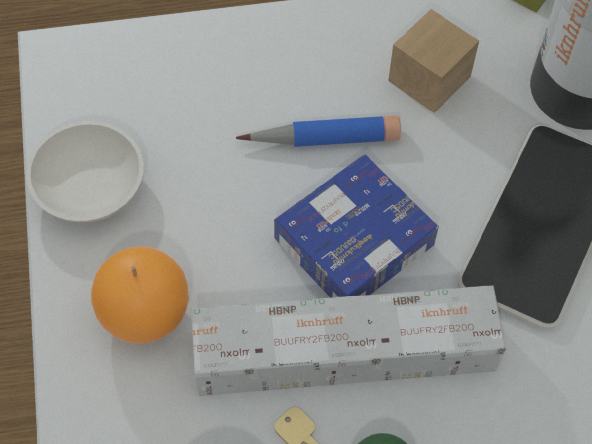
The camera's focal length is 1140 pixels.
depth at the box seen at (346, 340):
71.9 centimeters.
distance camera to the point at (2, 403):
155.9 centimeters.
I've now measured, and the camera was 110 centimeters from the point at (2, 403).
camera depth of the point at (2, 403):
110 centimeters.
